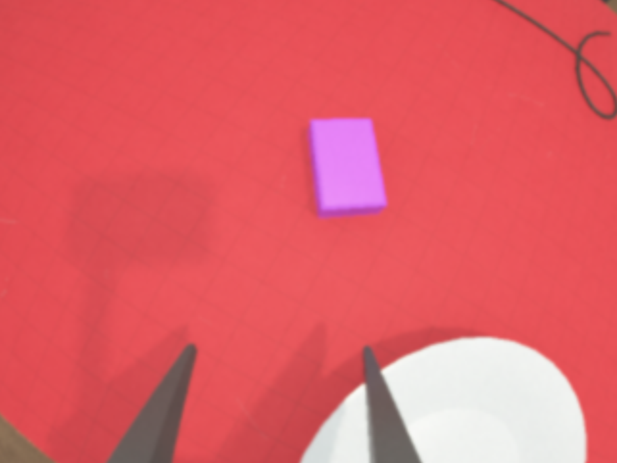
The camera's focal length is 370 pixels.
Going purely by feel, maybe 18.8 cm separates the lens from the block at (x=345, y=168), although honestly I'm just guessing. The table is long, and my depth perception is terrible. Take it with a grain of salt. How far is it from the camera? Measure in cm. around 16.2 centimetres
